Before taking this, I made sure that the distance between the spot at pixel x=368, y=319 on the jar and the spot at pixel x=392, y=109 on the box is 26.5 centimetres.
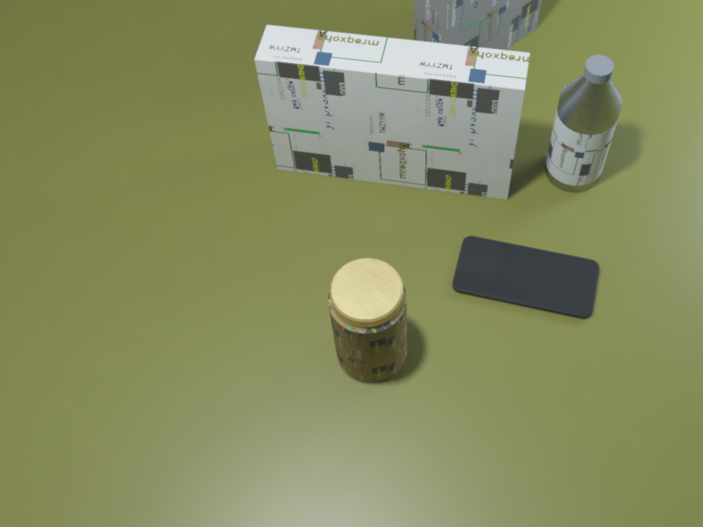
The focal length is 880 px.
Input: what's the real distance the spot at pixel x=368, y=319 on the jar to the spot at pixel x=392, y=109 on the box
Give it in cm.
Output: 26.5 centimeters.
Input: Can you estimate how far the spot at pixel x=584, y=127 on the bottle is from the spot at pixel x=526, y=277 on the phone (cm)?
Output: 18 centimeters.
